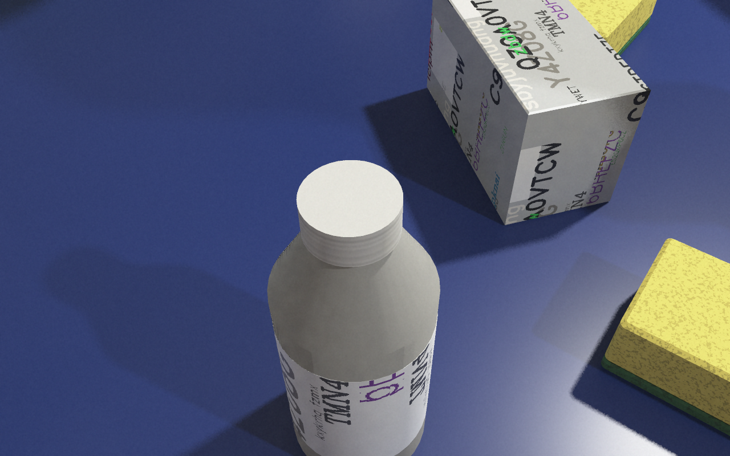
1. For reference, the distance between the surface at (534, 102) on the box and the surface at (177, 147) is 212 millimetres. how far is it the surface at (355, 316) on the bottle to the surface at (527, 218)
Around 190 millimetres
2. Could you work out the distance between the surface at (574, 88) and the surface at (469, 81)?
Around 66 millimetres
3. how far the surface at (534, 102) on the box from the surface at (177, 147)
212 millimetres
